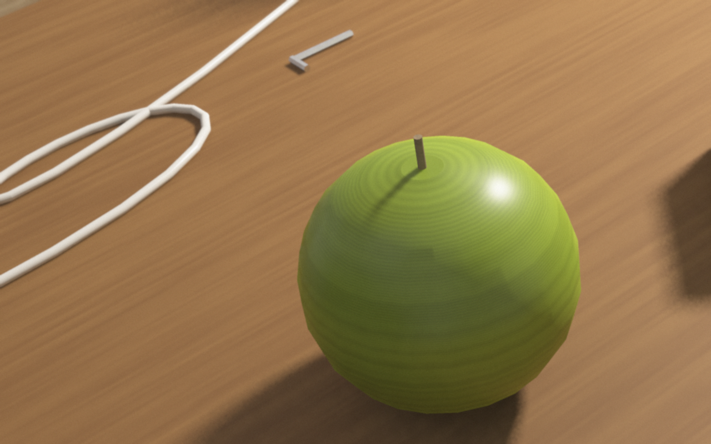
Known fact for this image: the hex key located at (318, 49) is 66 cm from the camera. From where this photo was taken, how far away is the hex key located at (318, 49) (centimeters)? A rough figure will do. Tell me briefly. 66 cm from the camera.
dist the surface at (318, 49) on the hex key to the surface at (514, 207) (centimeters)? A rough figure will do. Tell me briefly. Straight line: 30 cm.
